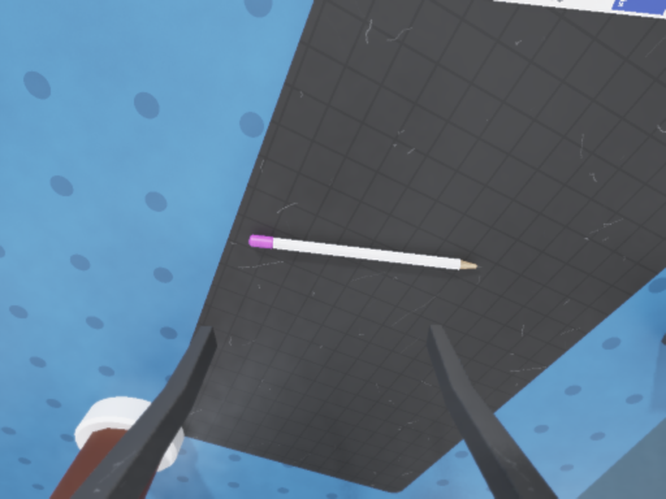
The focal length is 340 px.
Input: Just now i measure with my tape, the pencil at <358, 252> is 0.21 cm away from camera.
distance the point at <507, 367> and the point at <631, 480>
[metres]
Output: Roughly 2.319 m.
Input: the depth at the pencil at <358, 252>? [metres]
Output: It looks closer to 0.215 m, so I'd double-check that 0.21 cm.
